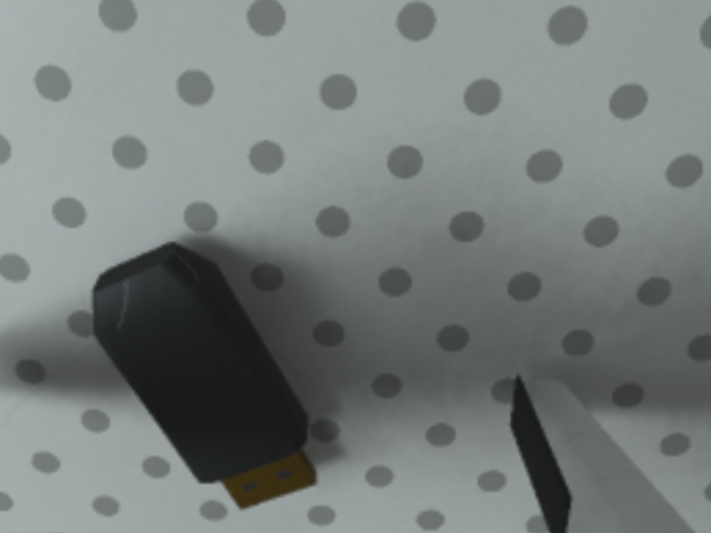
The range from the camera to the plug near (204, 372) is 12.7 cm.
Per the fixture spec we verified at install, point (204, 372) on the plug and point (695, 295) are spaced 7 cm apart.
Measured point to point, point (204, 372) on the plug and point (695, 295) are 7 cm apart.
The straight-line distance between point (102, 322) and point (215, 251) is 1.8 cm.
